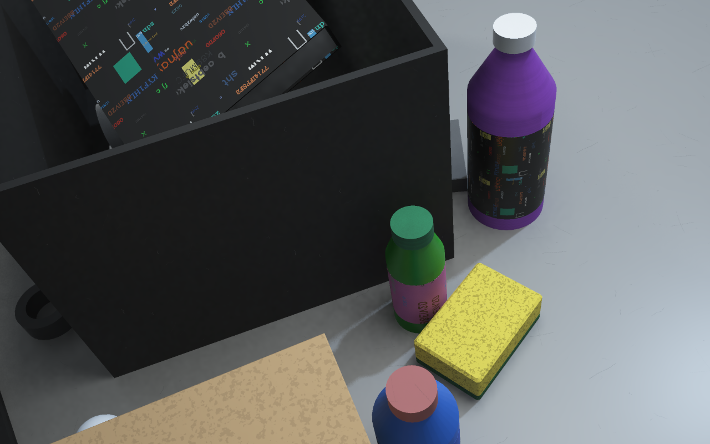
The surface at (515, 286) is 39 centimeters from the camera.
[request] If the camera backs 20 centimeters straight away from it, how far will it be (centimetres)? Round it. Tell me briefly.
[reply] That comes to 59 centimeters.
